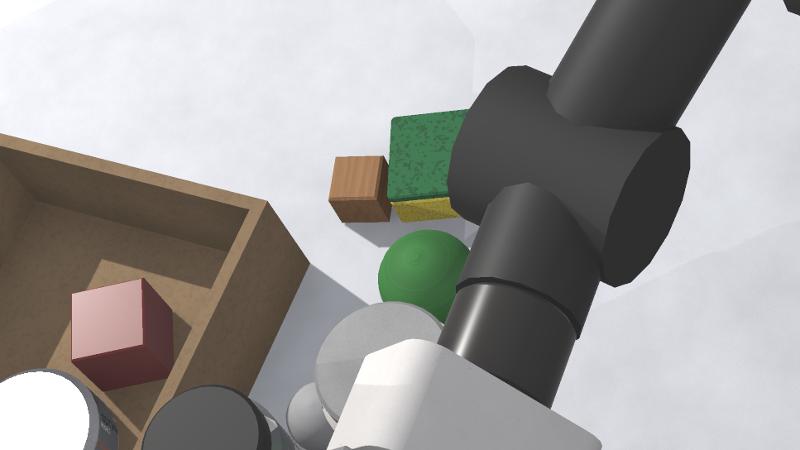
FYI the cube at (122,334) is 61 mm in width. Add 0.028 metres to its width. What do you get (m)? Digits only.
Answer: 0.089
